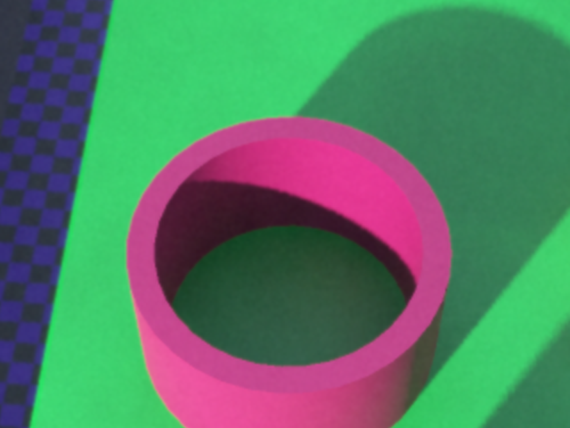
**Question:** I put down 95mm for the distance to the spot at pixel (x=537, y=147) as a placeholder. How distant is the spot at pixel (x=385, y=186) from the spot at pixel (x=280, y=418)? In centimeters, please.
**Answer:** 7.8 cm.

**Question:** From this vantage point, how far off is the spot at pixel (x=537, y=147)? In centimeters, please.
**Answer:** 46.2 cm.

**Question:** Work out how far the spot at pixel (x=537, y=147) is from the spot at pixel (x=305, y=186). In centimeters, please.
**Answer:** 8.8 cm.

